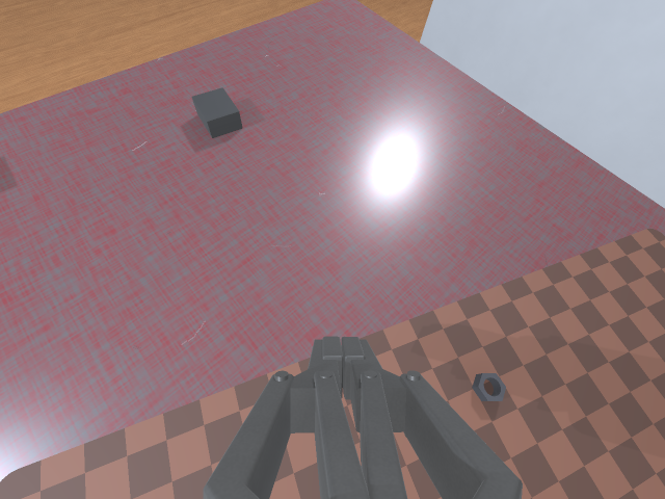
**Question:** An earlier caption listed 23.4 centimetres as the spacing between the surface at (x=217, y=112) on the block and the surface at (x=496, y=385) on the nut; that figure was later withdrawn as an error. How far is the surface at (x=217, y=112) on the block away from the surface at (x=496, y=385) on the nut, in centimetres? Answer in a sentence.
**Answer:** The direct distance between the surface at (x=217, y=112) on the block and the surface at (x=496, y=385) on the nut works out to 29.7 centimetres.

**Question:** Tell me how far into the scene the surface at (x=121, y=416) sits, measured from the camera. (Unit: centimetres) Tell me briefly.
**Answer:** The surface at (x=121, y=416) sits 17.8 centimetres from the camera.

